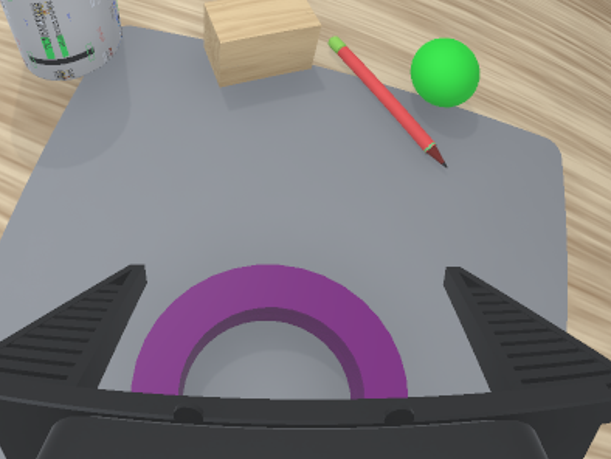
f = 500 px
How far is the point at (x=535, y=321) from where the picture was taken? 0.113m
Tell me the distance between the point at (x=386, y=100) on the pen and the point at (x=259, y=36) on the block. 0.084m
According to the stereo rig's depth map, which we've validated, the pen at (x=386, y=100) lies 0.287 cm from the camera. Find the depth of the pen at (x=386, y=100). About 0.287m, going by the photo. Is 0.287 cm a typo?
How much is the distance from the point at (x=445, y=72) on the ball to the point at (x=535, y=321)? 0.191m
